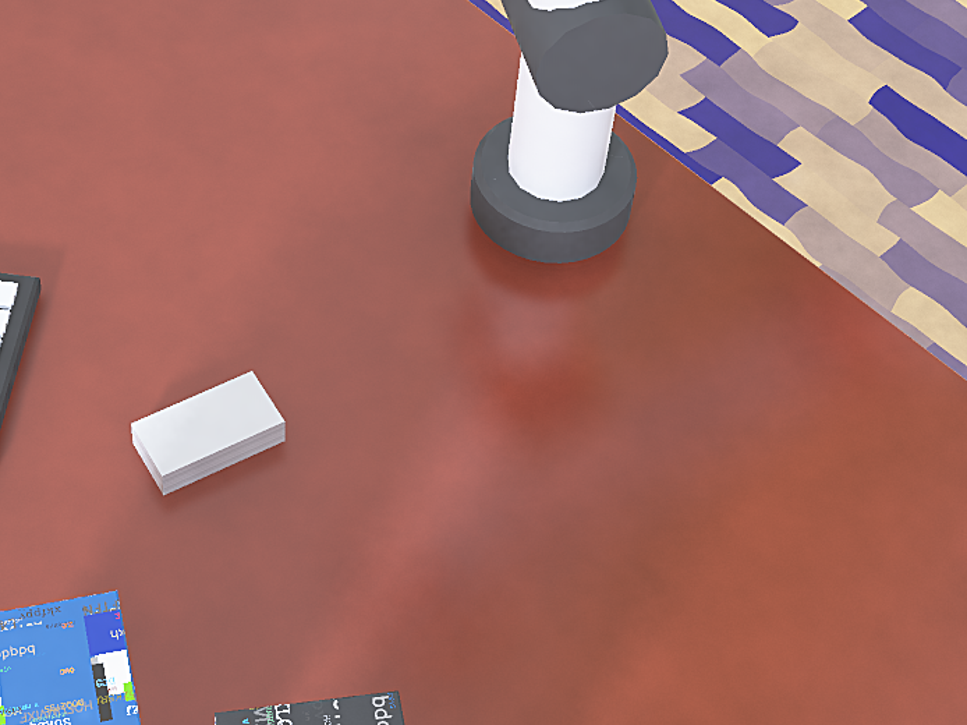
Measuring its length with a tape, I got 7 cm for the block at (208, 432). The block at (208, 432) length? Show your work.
Physical size = 7.0 cm, as given
Answer: 7.0 cm
